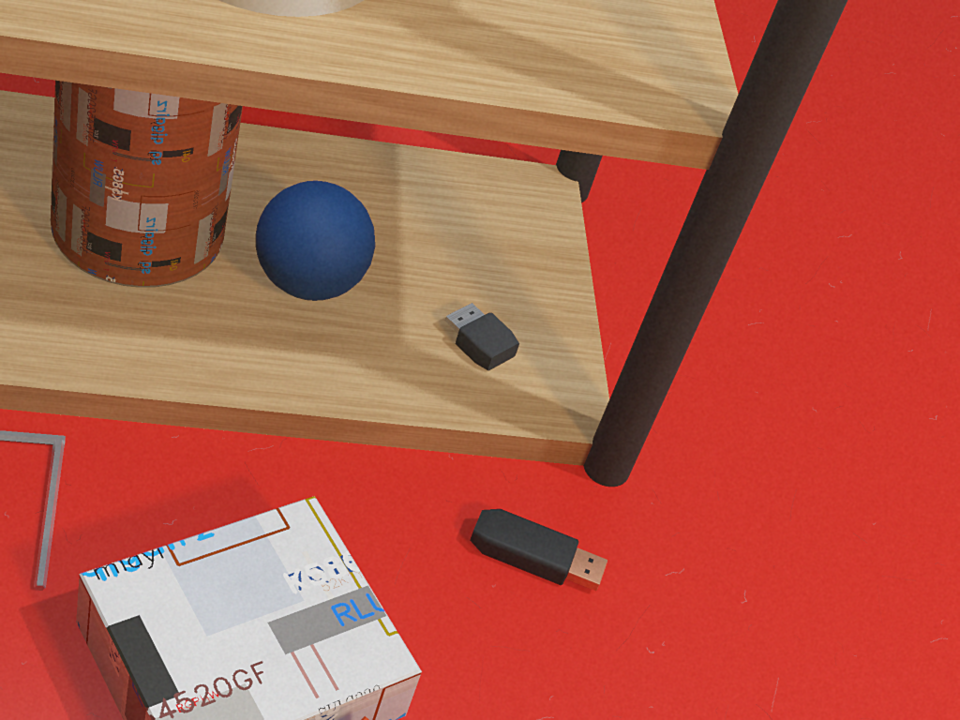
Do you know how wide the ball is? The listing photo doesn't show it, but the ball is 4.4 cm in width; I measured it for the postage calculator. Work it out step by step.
Real size = 4.4 cm (given)
So the width is 4.4 cm.
